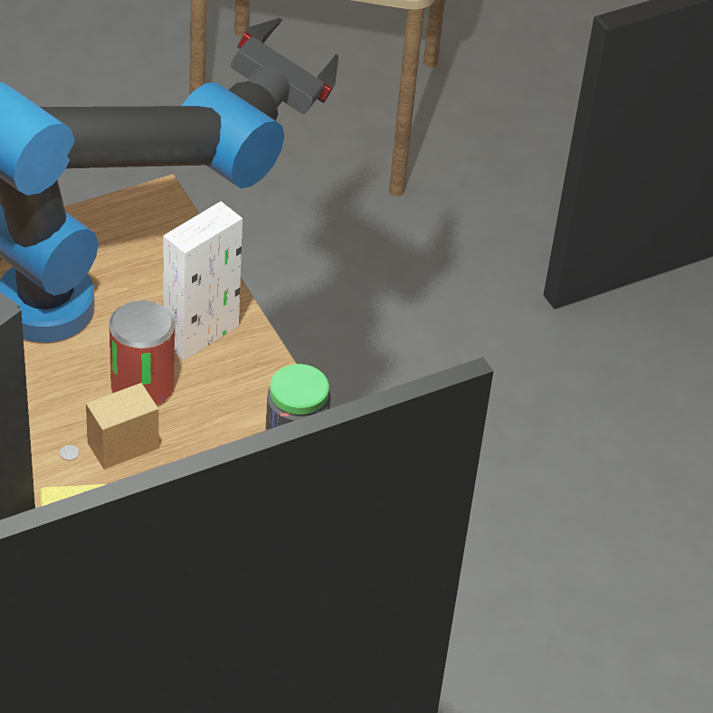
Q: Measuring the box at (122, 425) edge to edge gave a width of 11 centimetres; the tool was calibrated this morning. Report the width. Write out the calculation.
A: Actual span ≈ 11.0 cm (given)
There's nothing to calculate: the width is 11.0 cm.
